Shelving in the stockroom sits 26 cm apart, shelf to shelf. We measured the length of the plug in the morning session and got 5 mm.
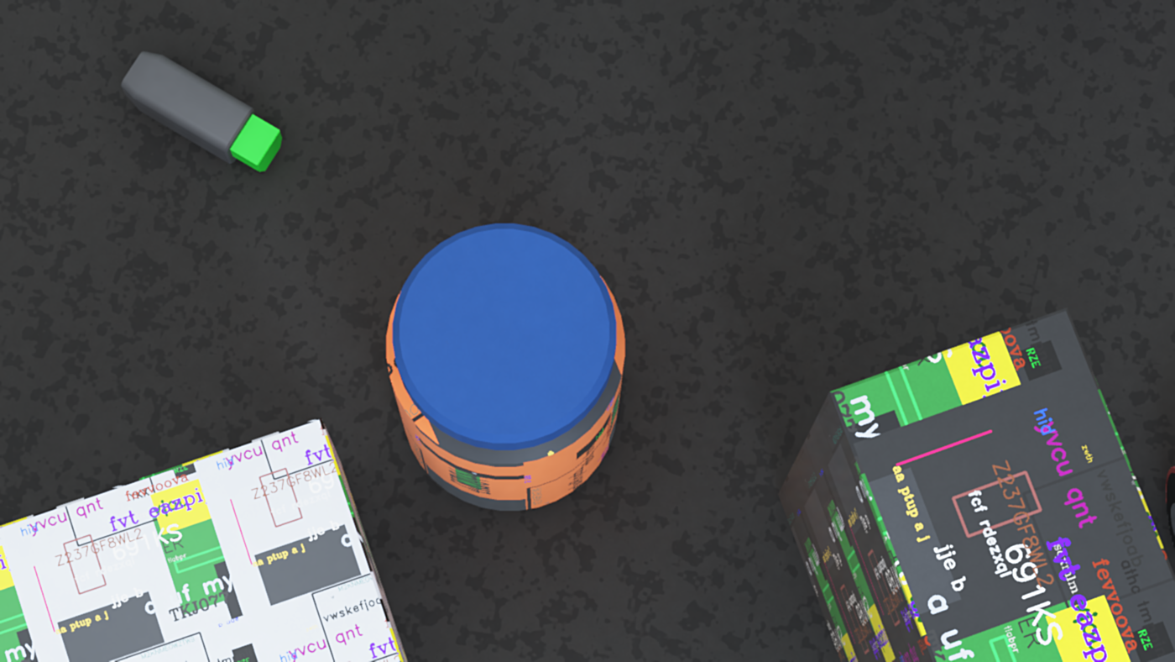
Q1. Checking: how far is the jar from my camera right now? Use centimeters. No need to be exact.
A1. 78 cm

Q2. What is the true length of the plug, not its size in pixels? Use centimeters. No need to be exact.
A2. 5 mm can't be right. It looks like about 5 cm.

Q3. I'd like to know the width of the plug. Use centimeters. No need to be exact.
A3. 2 cm

